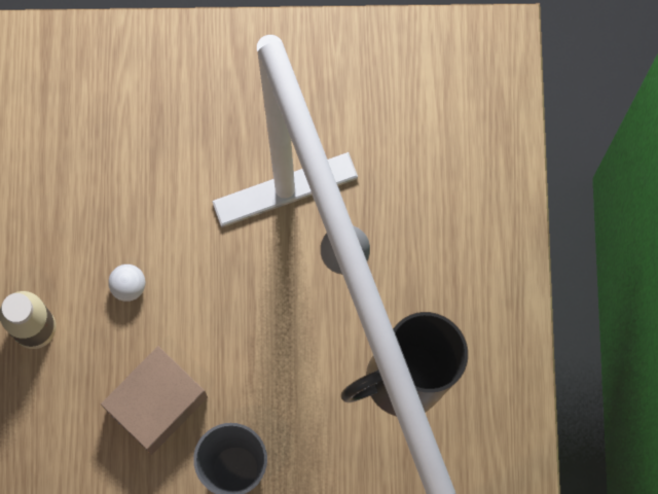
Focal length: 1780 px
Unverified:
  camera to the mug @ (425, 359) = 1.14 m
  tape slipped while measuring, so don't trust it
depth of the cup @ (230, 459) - 1.9 m.
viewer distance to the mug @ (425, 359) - 1.58 m.
